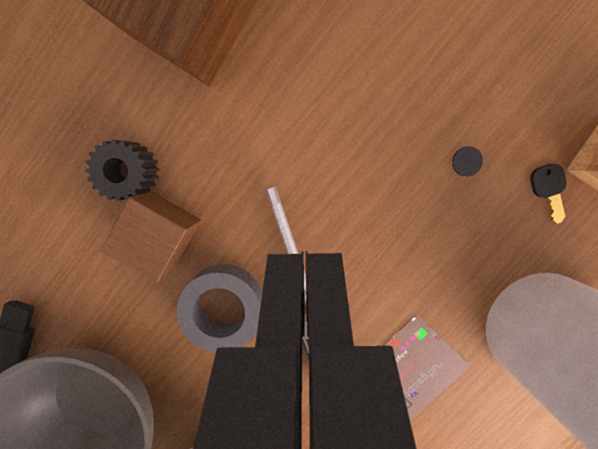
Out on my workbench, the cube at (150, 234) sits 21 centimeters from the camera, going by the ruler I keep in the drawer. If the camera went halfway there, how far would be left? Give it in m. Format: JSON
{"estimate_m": 0.105}
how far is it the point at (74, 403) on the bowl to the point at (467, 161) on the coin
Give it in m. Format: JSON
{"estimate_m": 0.305}
